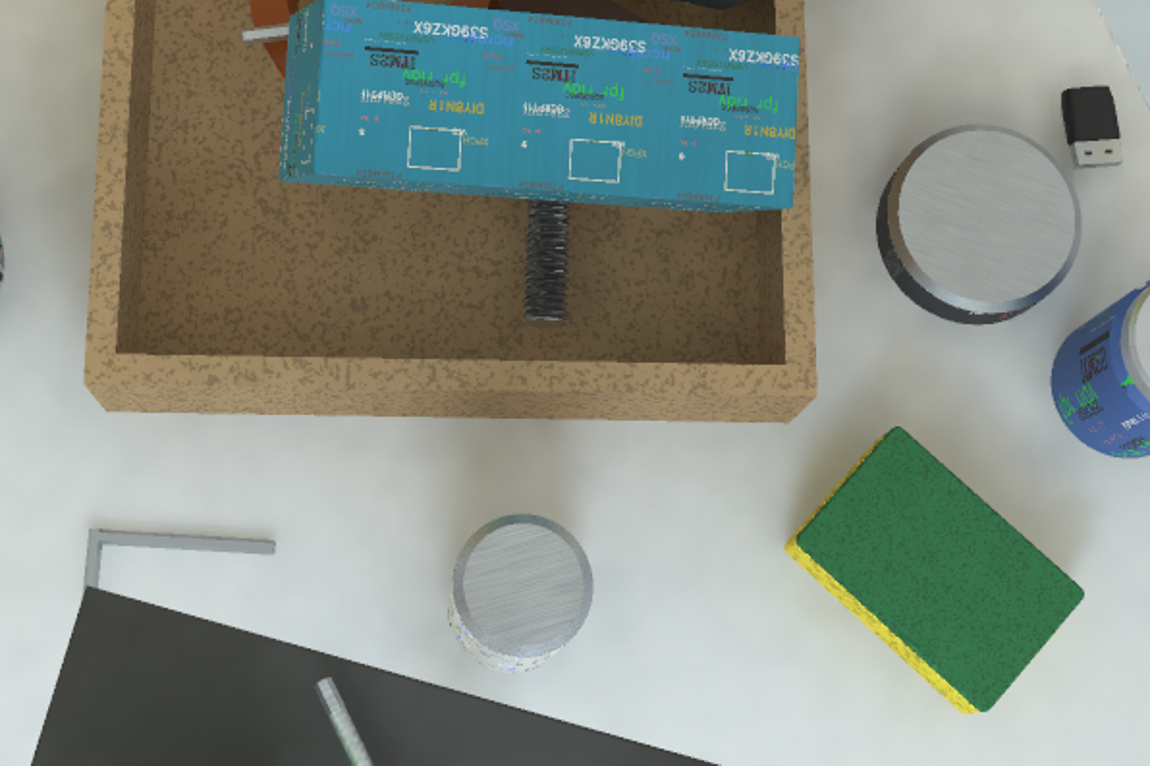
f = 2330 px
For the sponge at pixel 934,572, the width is 7 centimeters.
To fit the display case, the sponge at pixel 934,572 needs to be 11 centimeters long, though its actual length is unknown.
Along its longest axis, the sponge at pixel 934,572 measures 10 centimeters.
